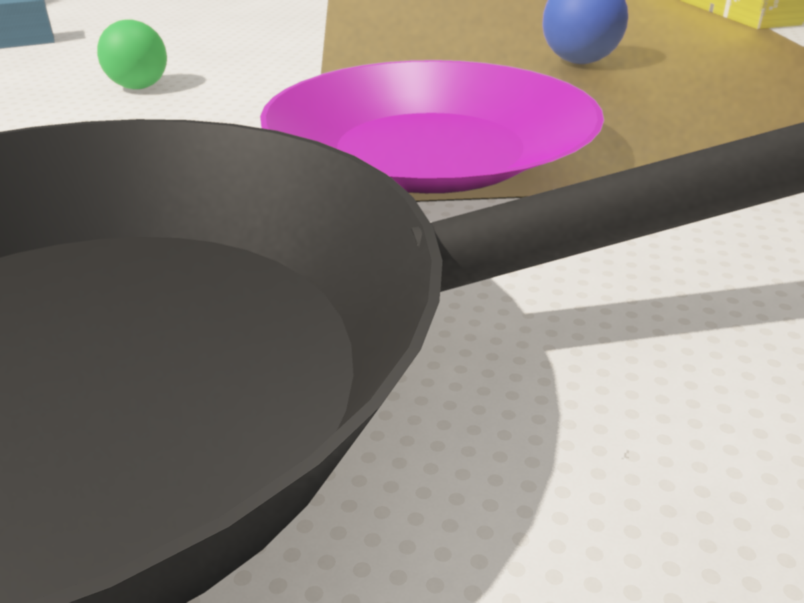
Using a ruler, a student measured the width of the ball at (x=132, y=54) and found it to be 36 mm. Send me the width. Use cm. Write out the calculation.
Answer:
Actual size = 3.6 cm (from the question)
Answer: 3.6 cm
